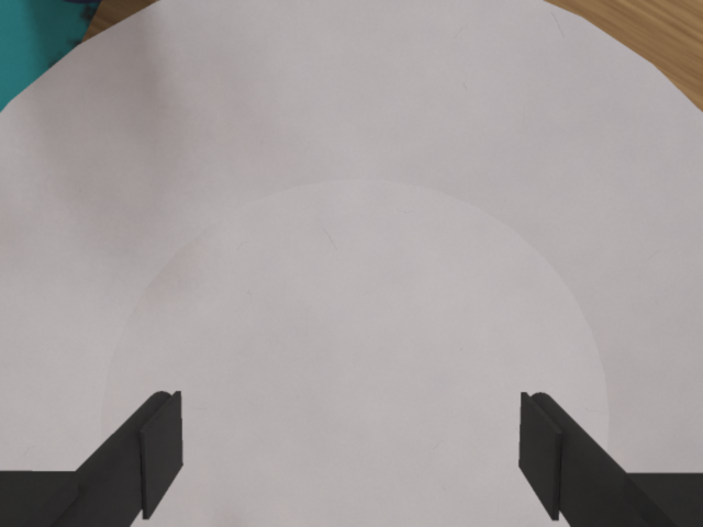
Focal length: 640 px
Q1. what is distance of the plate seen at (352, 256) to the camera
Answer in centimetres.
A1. 18.8 cm.

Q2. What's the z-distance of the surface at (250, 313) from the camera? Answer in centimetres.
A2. 18.9 cm.

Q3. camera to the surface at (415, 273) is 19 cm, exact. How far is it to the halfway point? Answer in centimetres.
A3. 9.5 cm.

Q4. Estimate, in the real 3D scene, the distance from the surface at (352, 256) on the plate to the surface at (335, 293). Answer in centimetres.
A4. 1.2 cm.

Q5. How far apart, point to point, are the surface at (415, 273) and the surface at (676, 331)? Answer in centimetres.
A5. 7.9 cm.

